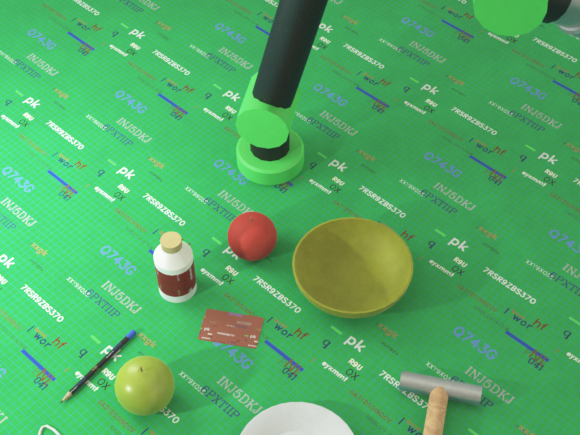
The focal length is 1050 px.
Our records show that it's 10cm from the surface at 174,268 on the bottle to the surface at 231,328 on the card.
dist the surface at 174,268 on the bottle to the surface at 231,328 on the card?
From what you told me, 10cm.
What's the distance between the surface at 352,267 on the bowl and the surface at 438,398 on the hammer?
It comes to 21cm.
